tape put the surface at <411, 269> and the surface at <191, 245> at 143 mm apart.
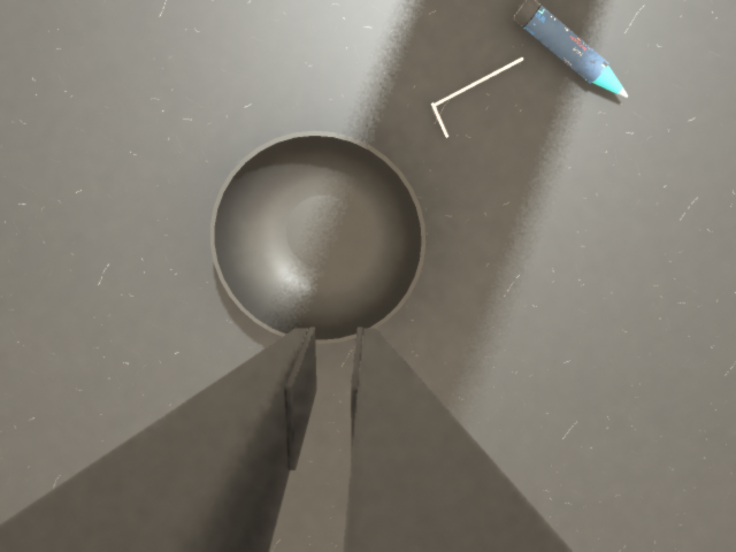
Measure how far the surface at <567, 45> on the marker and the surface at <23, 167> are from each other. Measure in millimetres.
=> 332 mm.
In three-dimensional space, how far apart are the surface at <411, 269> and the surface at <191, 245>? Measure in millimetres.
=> 143 mm.
